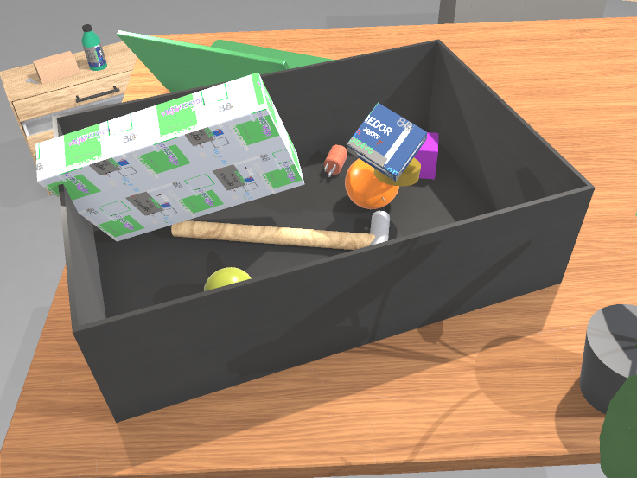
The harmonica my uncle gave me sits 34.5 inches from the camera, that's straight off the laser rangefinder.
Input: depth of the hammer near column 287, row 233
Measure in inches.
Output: 36 inches.
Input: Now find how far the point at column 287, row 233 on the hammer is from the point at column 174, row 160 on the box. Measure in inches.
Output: 8.1 inches.
